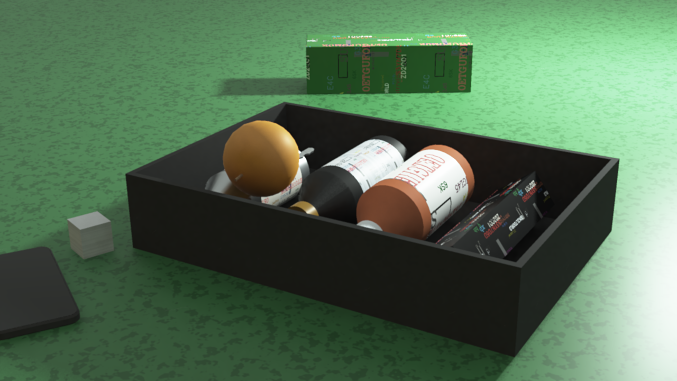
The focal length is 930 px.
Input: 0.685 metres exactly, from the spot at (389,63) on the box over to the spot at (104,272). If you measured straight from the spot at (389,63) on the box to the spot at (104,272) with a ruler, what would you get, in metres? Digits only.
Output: 0.685
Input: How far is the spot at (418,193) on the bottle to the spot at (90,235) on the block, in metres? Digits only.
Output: 0.329
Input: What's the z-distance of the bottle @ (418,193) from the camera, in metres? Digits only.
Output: 0.883
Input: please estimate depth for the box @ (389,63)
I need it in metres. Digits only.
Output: 1.446
